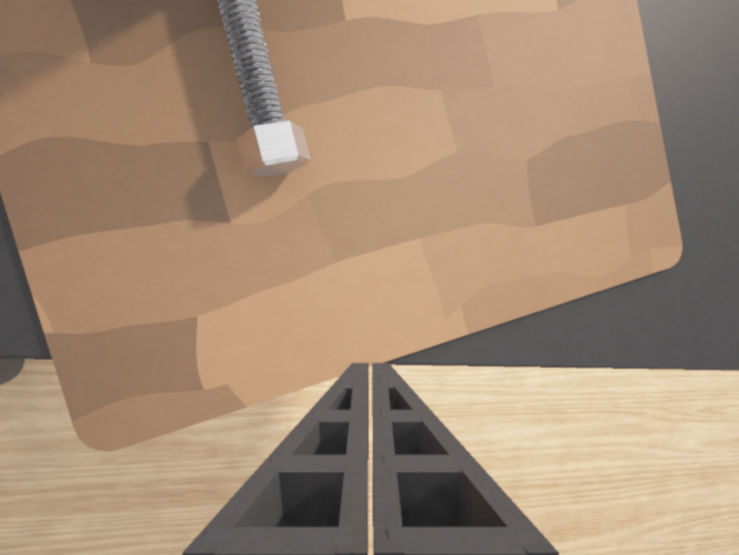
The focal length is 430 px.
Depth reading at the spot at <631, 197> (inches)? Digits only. 10
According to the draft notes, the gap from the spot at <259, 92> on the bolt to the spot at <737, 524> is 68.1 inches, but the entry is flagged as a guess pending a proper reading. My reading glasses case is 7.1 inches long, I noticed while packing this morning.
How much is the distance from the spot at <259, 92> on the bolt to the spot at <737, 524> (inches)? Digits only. 72.8
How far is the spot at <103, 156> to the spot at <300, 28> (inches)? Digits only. 4.1
